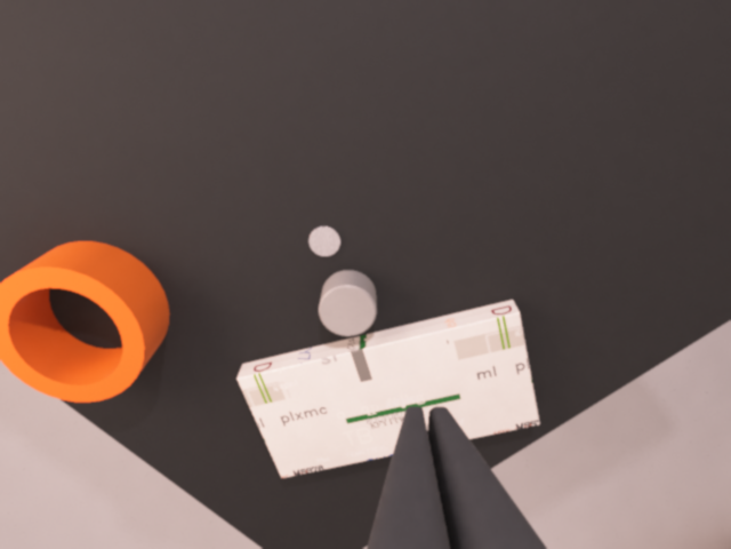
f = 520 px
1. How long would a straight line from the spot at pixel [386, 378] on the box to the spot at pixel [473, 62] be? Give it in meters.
0.228
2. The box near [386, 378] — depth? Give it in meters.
0.394
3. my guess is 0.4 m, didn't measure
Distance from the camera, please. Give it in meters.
0.394
